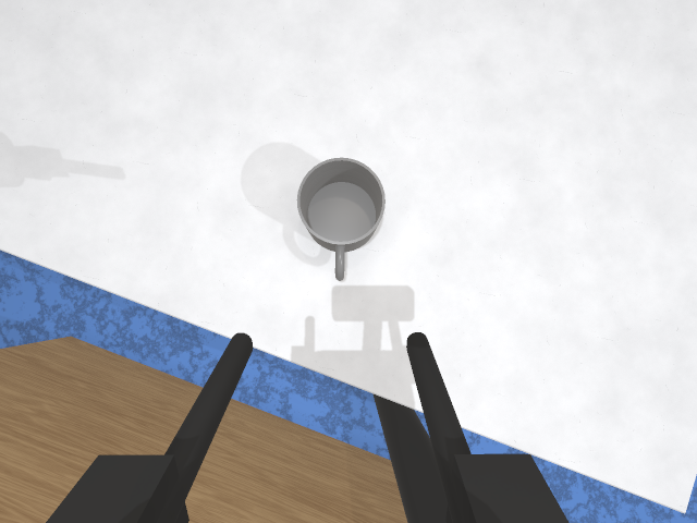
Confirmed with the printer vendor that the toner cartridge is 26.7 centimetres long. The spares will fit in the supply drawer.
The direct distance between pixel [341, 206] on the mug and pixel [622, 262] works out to 36.1 centimetres.
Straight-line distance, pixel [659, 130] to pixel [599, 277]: 21.1 centimetres.
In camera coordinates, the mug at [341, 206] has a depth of 43.6 centimetres.
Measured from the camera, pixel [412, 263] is 43.6 centimetres away.
